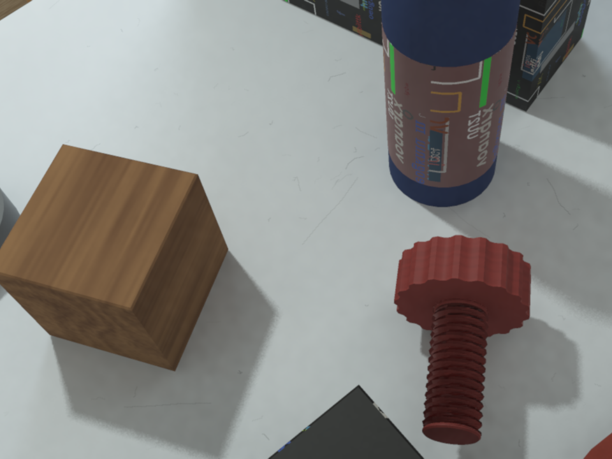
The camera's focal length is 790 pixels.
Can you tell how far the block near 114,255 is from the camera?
~272 mm
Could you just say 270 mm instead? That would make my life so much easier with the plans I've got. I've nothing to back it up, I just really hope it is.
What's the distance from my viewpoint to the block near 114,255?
~272 mm
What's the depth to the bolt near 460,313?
~271 mm
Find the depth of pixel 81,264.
~272 mm
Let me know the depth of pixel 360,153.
~352 mm
